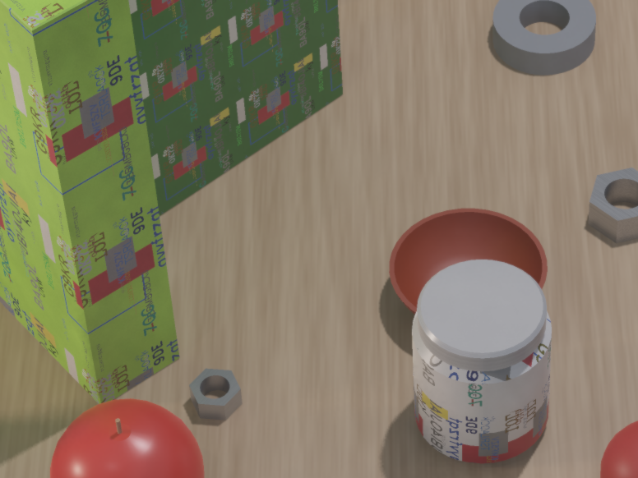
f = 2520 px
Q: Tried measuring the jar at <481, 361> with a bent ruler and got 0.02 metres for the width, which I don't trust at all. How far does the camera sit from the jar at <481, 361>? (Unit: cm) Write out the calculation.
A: Physical size ≈ 7.4 cm
Edges: (413, 361), (550, 361)
Apparent size = 550 − 413 = 137 px
Depth = focal length × physical size / apparent size = 2520 × 7.4 / 137 = 136.1 cm
